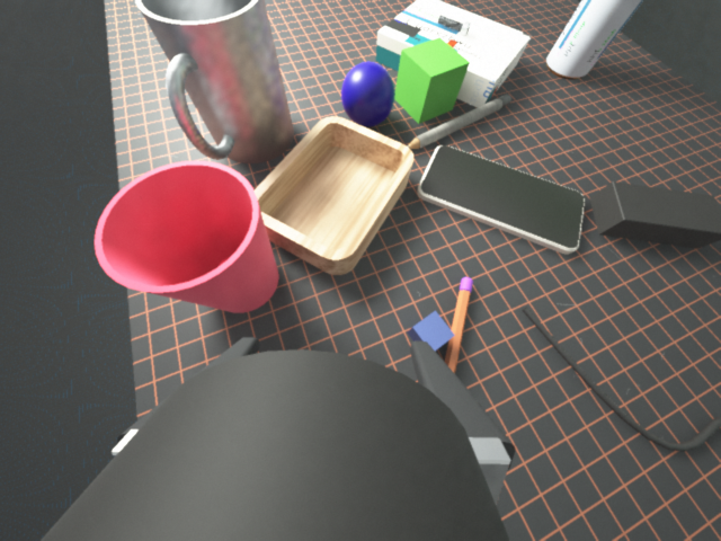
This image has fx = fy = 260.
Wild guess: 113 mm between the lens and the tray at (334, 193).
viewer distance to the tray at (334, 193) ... 242 mm
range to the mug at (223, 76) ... 183 mm
